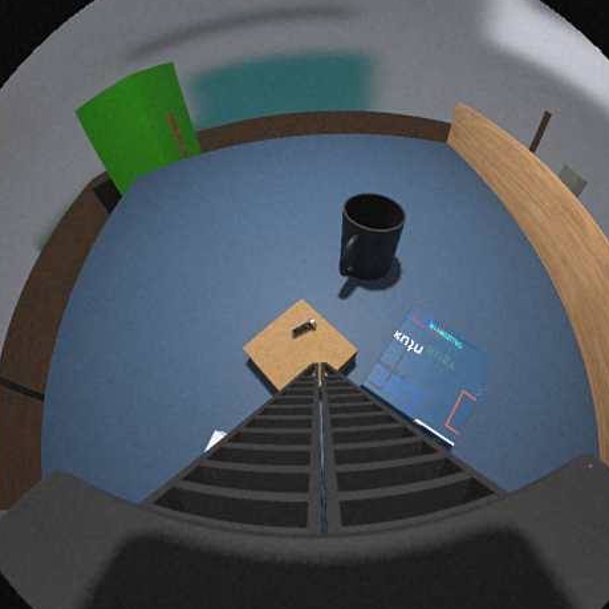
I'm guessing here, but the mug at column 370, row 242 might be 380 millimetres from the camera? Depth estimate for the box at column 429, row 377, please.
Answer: Approximately 252 millimetres.
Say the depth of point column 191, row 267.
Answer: Approximately 419 millimetres.
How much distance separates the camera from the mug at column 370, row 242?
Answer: Approximately 301 millimetres.
